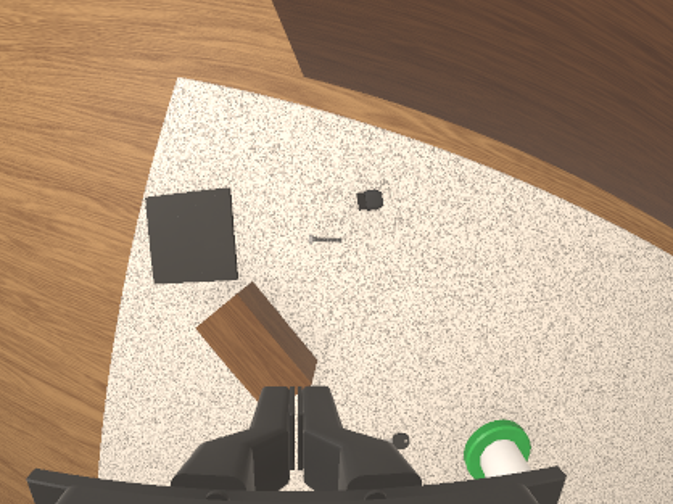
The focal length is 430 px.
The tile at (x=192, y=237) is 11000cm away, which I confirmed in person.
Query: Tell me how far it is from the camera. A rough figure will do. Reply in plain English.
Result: About 48cm, going by the photo. Is 11000cm a typo?
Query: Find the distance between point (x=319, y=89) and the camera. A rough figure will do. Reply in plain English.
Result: Around 125cm.
